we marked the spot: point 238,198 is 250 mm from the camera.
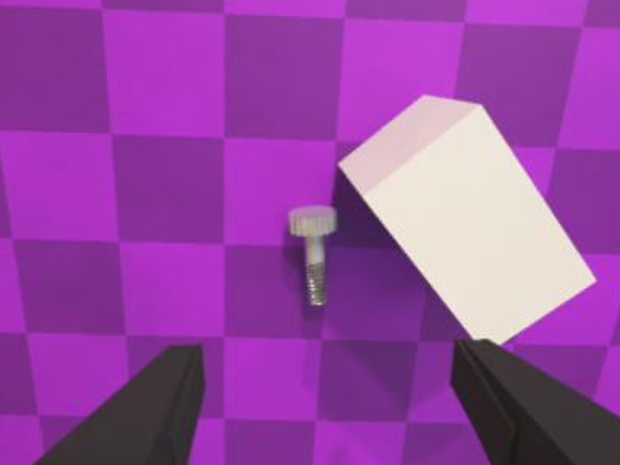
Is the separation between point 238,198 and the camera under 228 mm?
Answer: No.
